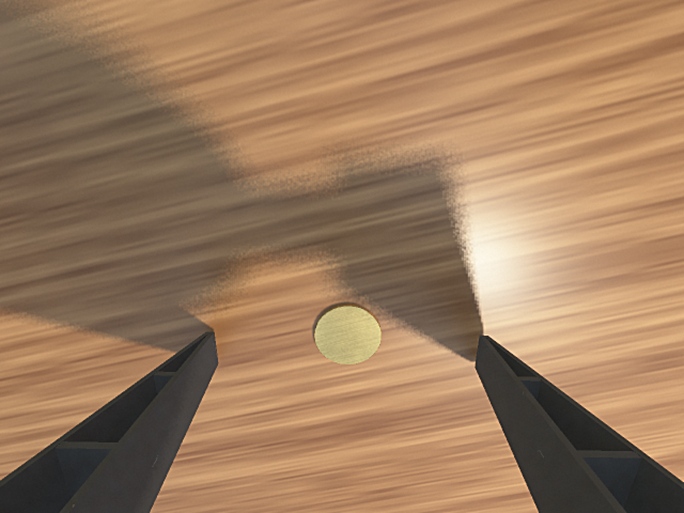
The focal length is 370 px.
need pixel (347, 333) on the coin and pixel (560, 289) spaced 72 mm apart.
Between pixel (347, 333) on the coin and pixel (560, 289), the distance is 75 mm.
